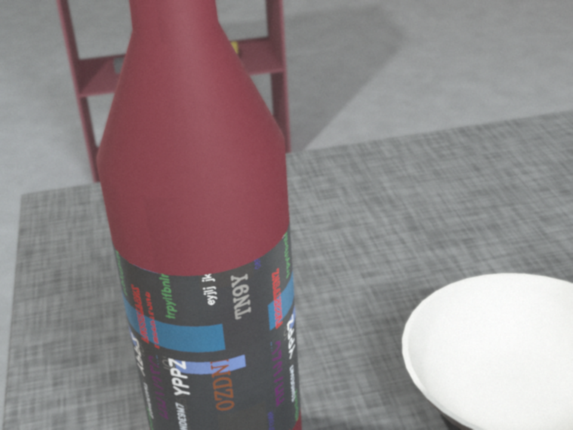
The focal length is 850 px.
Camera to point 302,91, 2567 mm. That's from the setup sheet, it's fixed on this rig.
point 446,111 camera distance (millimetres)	2408
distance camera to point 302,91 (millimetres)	2567
